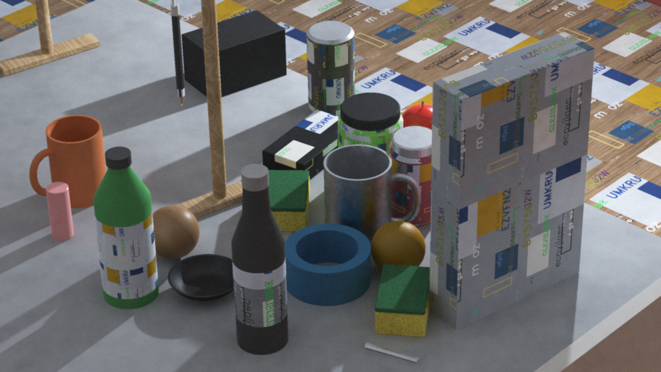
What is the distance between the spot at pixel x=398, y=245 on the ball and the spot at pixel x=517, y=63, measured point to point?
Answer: Around 29 centimetres
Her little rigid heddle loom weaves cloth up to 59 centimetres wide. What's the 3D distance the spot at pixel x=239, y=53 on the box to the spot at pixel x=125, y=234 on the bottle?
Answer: Around 54 centimetres
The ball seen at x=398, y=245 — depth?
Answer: Around 216 centimetres
